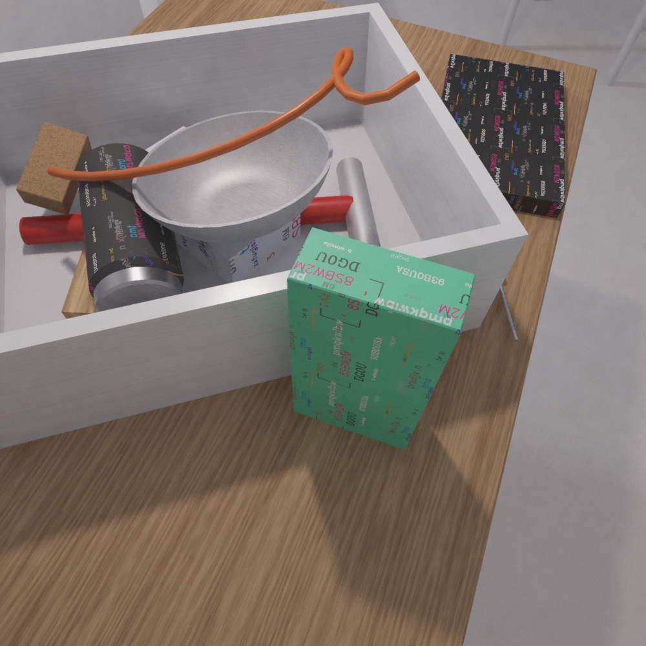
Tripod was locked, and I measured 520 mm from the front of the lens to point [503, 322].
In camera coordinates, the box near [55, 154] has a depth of 517 mm.
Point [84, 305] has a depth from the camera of 472 mm.
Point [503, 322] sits 520 mm from the camera.
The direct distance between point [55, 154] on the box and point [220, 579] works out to 416 mm.
